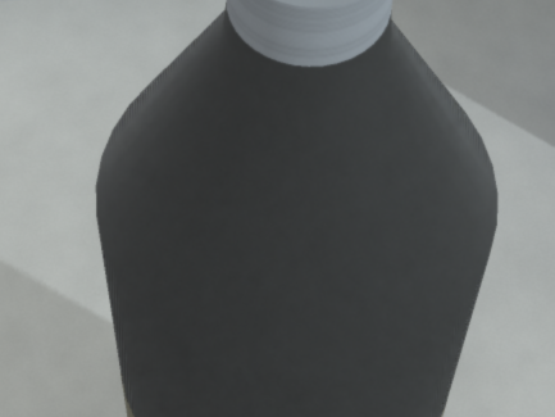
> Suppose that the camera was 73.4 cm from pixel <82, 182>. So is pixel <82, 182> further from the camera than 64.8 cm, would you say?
yep
